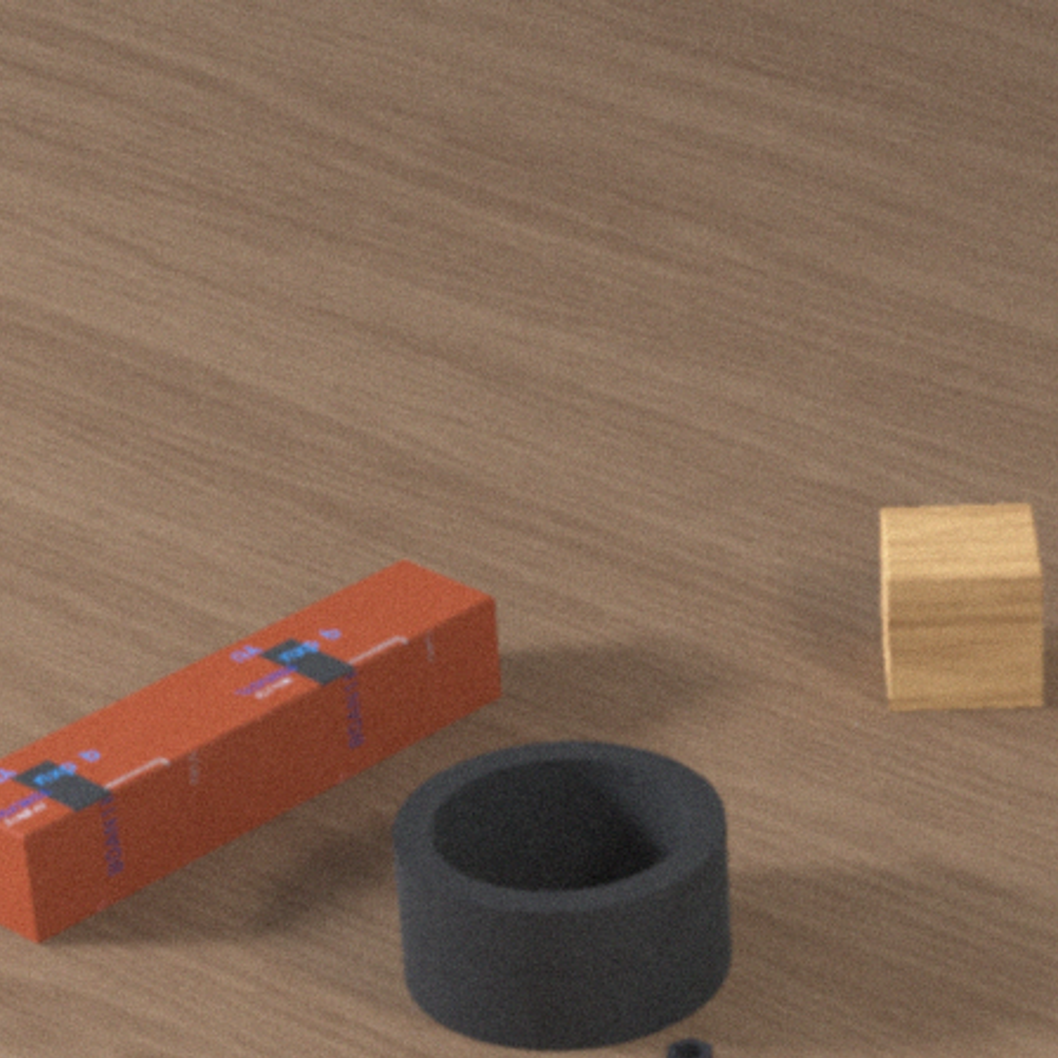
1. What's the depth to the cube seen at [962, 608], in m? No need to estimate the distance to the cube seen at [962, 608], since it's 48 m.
That 48 m doesn't fit this picture. I'd estimate 1.48 m.
